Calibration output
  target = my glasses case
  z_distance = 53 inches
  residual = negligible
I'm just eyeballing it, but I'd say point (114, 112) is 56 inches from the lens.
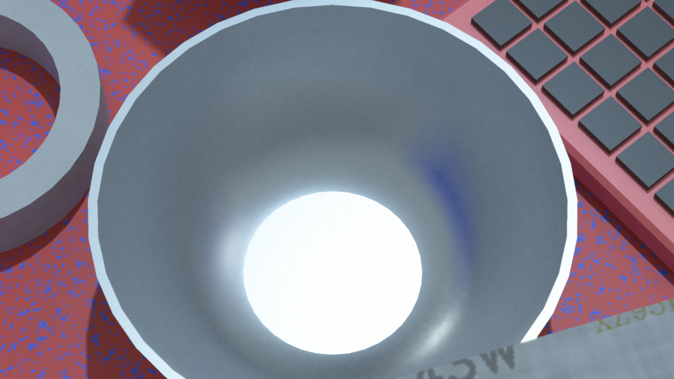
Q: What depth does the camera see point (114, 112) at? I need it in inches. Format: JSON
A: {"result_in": 22.2}
